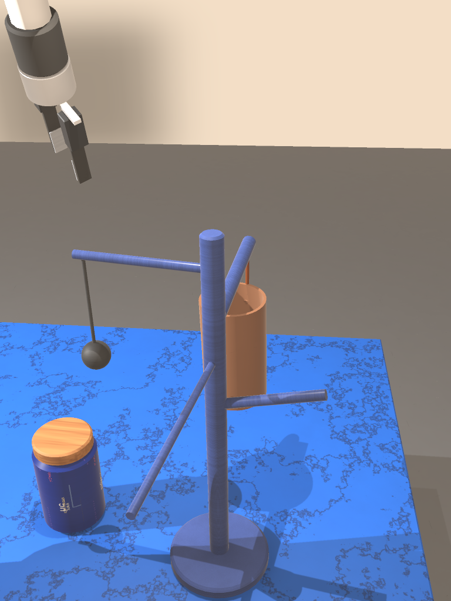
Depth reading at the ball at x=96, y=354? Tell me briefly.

The depth is 22.2 inches.

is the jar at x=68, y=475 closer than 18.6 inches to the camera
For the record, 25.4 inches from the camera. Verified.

nope

